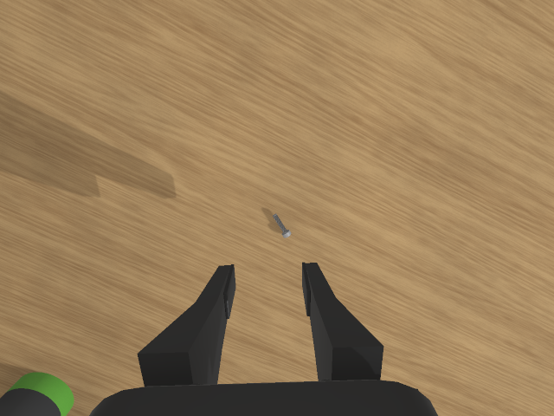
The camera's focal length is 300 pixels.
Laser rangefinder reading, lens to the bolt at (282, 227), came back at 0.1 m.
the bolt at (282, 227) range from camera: 0.1 m
